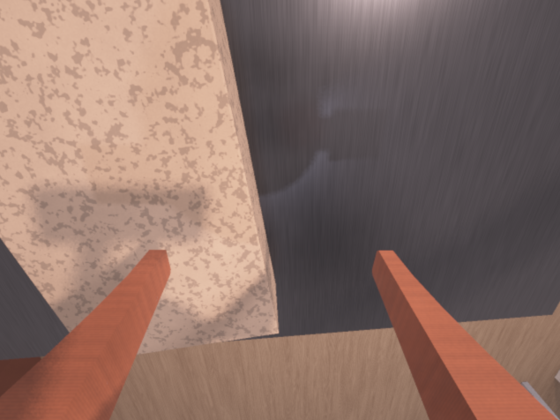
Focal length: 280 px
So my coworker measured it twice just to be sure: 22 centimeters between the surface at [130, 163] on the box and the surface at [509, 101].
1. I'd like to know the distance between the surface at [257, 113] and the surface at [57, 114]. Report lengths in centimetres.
approx. 9.5 centimetres
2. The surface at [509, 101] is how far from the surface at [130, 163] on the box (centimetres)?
22 centimetres
